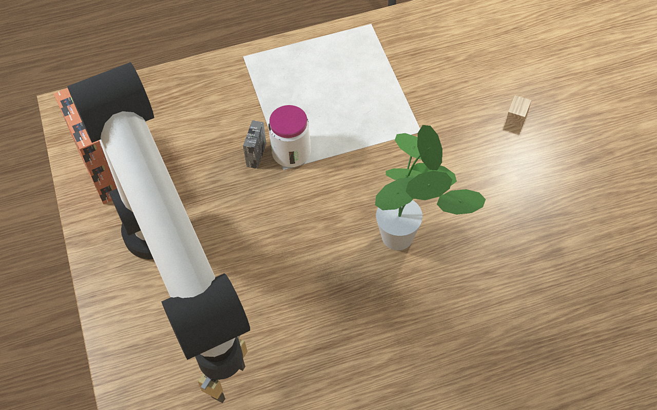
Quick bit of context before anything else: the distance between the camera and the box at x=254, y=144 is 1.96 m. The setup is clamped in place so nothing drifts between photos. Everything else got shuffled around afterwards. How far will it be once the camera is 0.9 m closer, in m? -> That comes to 1.06 m.
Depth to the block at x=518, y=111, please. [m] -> In camera coordinates, the block at x=518, y=111 has a depth of 2.04 m.
